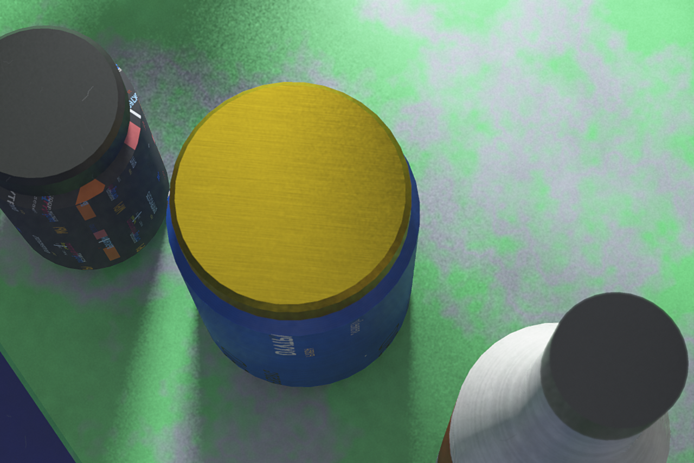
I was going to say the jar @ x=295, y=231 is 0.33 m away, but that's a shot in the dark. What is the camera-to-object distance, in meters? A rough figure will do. 0.44
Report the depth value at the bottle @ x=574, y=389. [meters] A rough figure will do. 0.31
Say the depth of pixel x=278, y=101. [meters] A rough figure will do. 0.46
